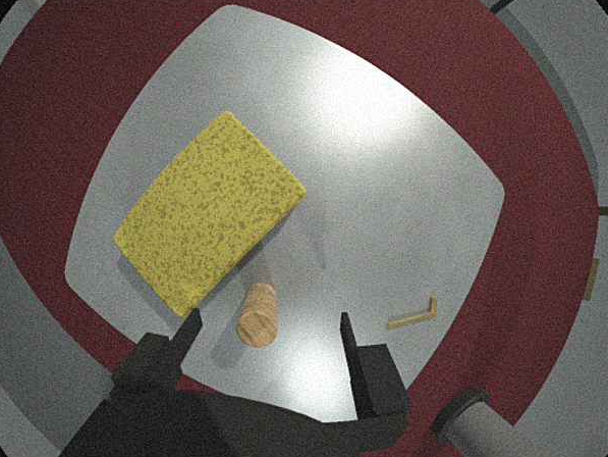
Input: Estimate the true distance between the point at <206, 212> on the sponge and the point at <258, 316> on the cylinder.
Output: 6.2 cm
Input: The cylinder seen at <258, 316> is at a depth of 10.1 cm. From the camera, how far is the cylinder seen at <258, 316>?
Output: 10.1 cm
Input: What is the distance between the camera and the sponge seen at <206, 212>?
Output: 12 cm
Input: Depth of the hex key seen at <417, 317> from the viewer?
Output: 16.4 cm
